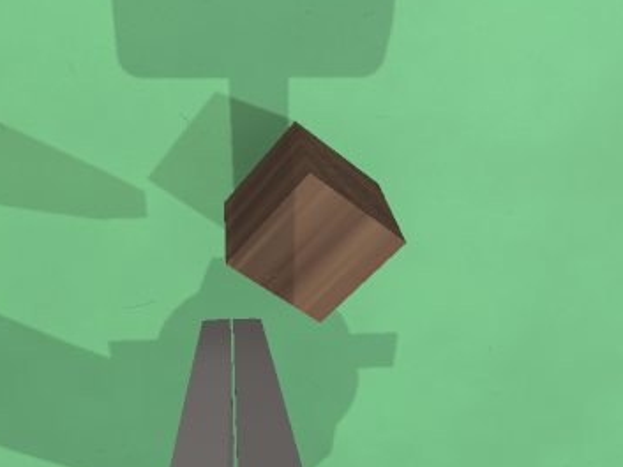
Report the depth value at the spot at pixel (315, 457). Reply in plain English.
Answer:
Somewhere near 250 mm.
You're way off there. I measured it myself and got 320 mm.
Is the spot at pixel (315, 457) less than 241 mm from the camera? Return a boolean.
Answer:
False
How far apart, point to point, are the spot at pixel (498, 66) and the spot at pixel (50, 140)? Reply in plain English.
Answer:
Straight line: 156 mm.
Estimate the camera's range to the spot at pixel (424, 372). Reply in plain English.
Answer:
The camera is 297 mm from the spot at pixel (424, 372).
